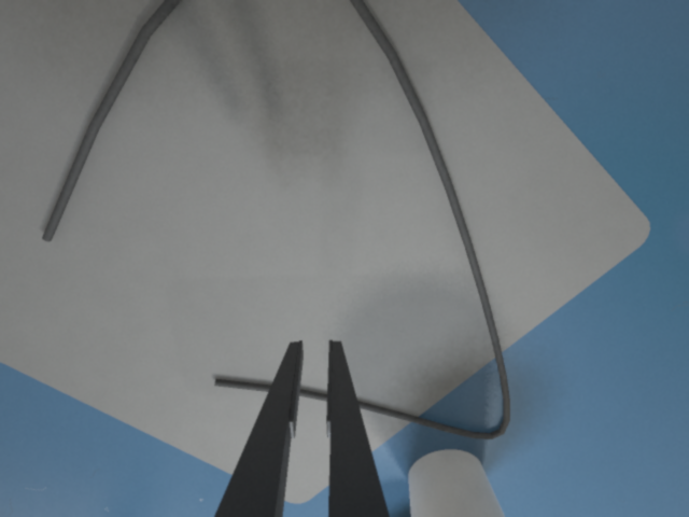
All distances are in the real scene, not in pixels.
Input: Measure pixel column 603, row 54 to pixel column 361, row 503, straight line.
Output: 16.9 centimetres
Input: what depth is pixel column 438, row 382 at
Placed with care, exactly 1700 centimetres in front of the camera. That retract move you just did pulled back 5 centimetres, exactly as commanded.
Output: I think there's been a mix-up: it looks like 23.3 centimetres, not 1700 centimetres.
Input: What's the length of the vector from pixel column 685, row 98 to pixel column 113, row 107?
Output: 21.7 centimetres
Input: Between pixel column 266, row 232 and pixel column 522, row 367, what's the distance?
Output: 15.1 centimetres
